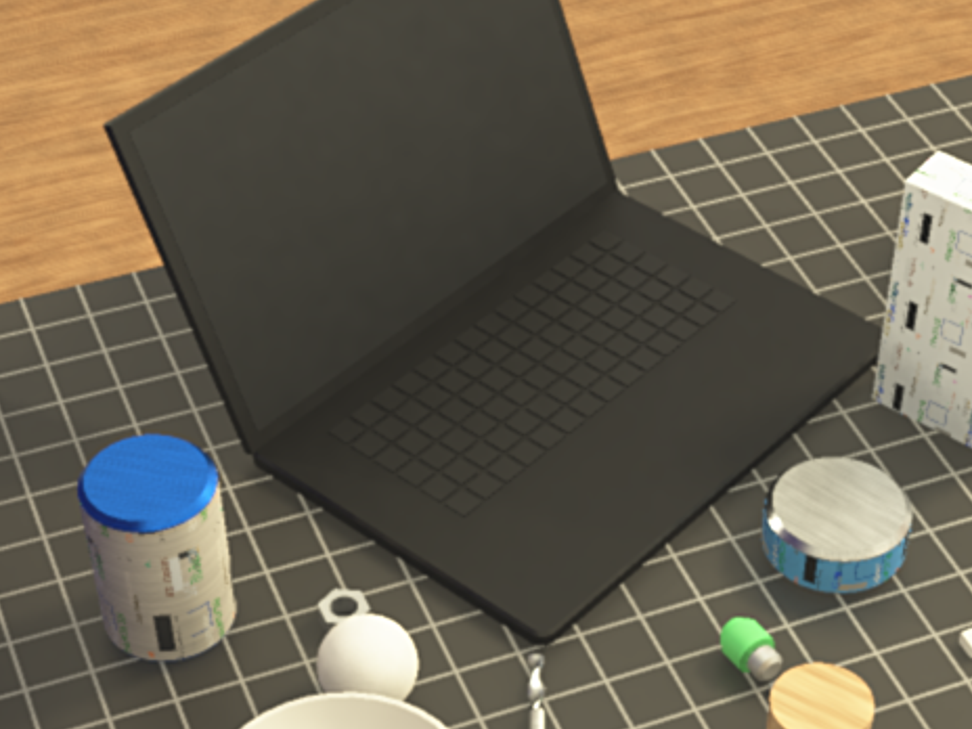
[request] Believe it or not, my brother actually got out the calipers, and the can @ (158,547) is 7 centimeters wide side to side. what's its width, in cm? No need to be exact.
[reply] 7 centimeters
